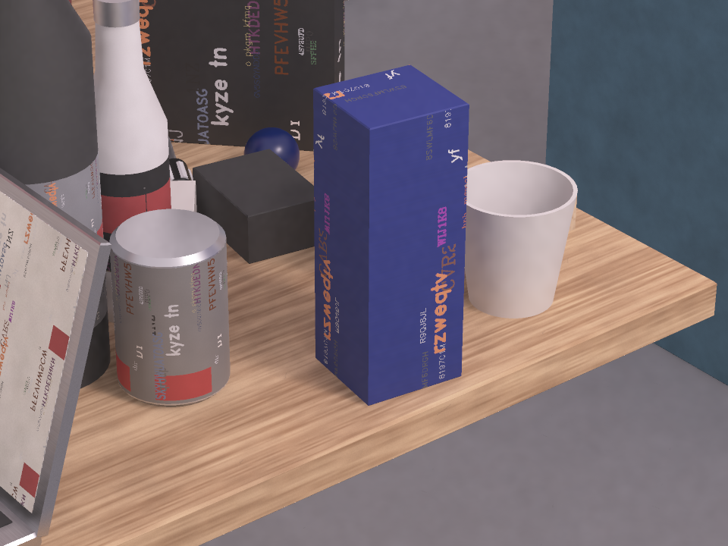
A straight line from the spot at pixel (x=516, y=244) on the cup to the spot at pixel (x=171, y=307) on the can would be 0.25 m long.
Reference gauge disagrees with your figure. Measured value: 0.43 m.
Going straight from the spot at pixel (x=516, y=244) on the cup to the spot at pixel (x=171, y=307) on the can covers 0.43 m.
